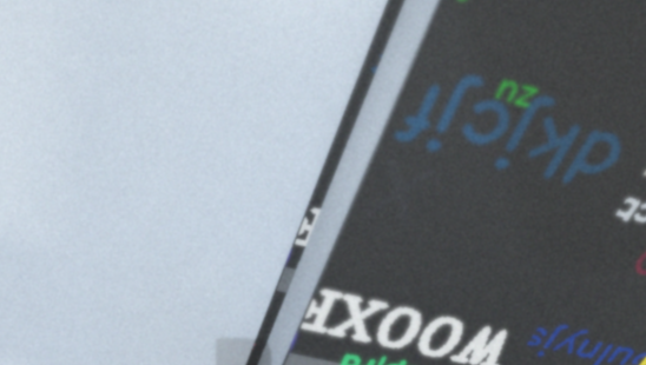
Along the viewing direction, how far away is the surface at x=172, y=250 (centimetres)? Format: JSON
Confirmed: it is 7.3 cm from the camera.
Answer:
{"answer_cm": 7.3}
